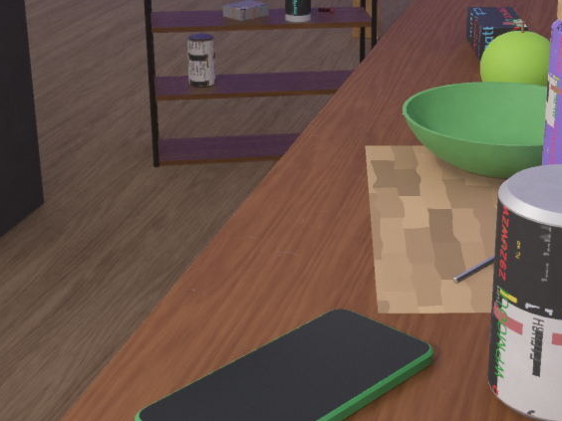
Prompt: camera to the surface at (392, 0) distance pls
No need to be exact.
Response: 453 centimeters

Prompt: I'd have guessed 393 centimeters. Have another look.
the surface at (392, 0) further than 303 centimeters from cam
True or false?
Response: True

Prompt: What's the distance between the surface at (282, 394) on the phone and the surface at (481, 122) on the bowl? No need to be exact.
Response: 43 centimeters

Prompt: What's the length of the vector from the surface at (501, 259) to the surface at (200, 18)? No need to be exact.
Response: 230 centimeters

